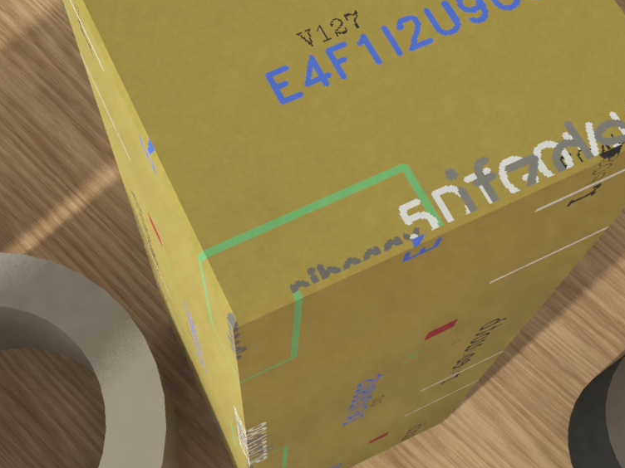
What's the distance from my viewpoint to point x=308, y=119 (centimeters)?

Approximately 12.8 cm

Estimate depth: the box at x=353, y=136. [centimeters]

Approximately 12.8 cm

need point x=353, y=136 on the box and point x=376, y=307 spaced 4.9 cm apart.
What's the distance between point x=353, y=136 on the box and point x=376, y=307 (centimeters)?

Approximately 2.8 cm

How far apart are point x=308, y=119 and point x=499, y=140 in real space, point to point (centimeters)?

Approximately 2.5 cm

